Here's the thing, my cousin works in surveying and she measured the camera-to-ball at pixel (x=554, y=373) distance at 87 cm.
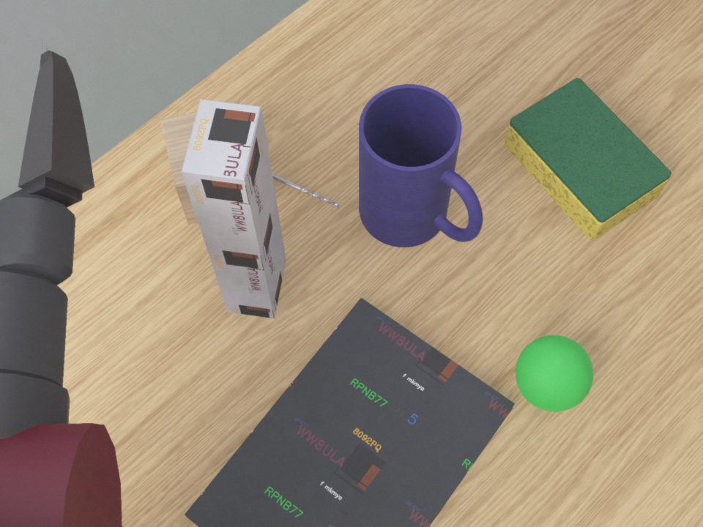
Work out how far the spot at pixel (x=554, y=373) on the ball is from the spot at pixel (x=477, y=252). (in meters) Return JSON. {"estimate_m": 0.181}
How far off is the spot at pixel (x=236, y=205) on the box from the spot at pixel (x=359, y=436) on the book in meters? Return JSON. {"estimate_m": 0.276}
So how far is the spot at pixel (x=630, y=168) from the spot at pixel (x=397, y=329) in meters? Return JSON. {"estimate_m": 0.296}
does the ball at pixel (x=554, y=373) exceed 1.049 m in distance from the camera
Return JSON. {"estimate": false}
